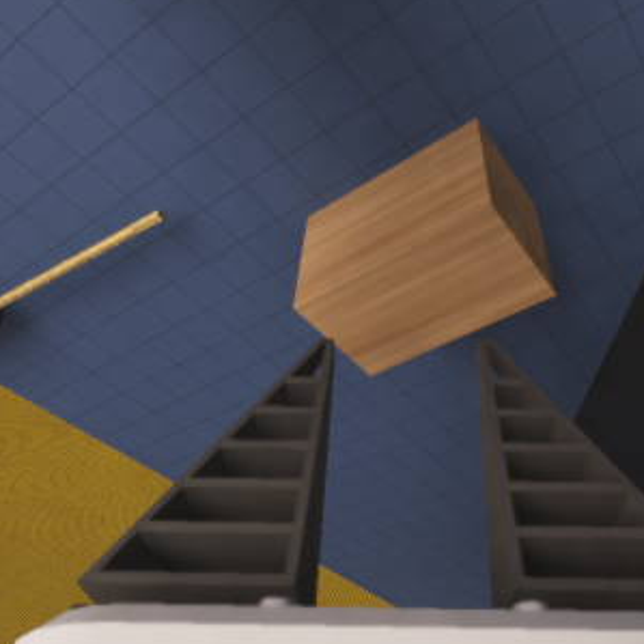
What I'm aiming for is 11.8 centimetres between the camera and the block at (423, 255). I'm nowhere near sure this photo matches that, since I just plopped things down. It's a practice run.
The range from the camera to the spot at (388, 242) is 15.6 centimetres.
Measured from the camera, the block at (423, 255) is 15.1 centimetres away.
